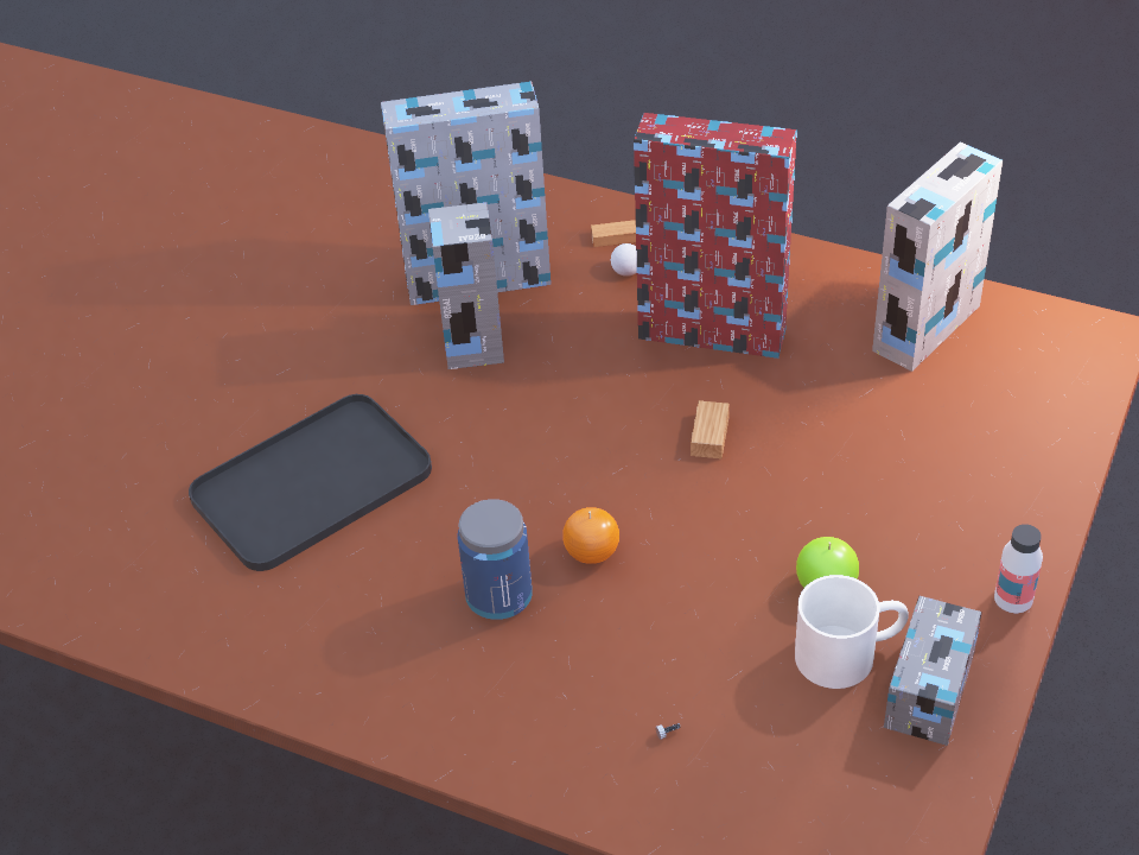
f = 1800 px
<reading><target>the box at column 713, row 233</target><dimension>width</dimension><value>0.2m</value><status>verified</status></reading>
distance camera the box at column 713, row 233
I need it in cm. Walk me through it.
Actual size ≈ 20.0 cm (from the question)
Edge pixels: (636, 231), (789, 239)
Size in pixels = √((789 - 636)² + (239 - 231)²) = 153 px
Depth = focal length · actual size / size in pixels = 1800 · 20.0 / 153 = 235.3 cm
